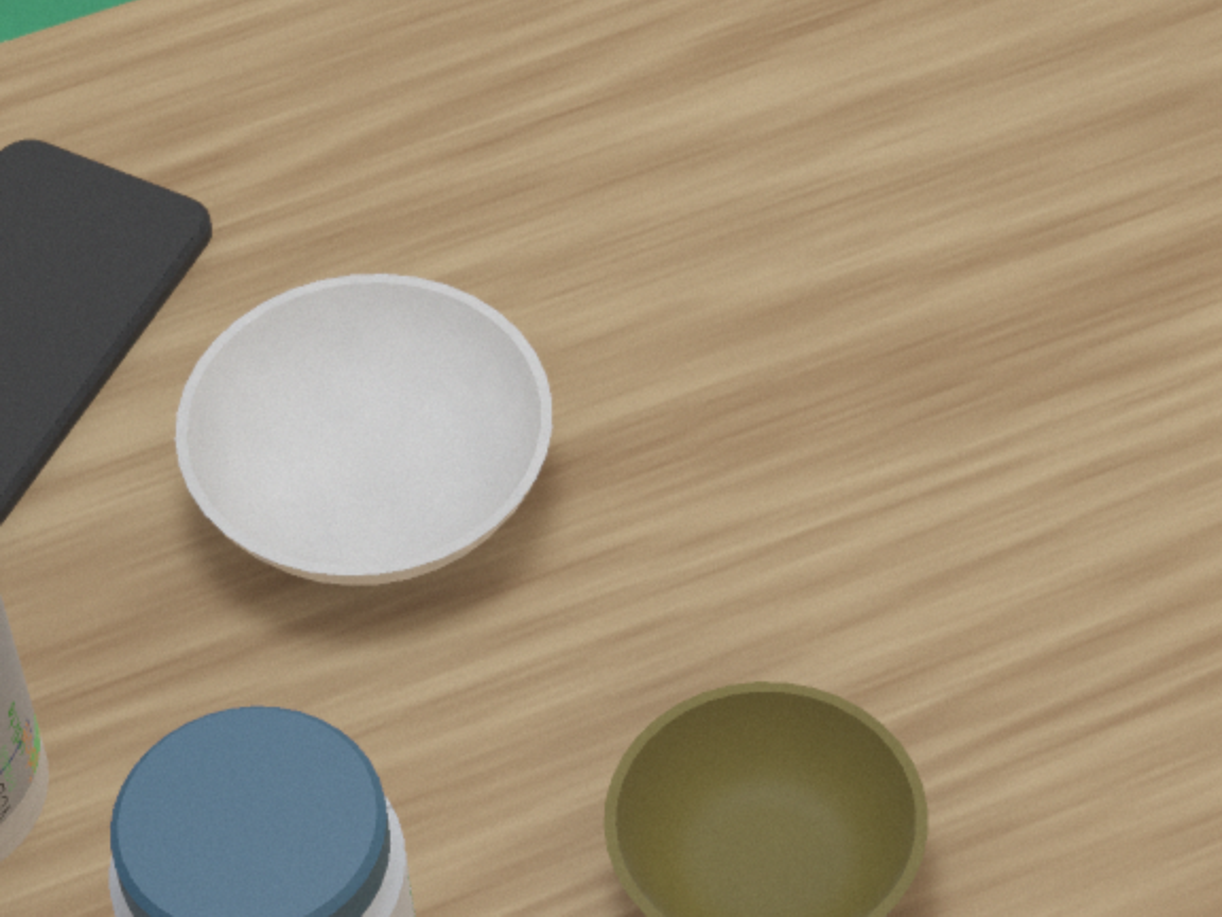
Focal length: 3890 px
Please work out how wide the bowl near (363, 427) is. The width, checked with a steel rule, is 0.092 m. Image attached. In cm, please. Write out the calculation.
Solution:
Actual span ≈ 9.2 cm (your figure)
There's nothing to calculate: the width is 9.2 cm.
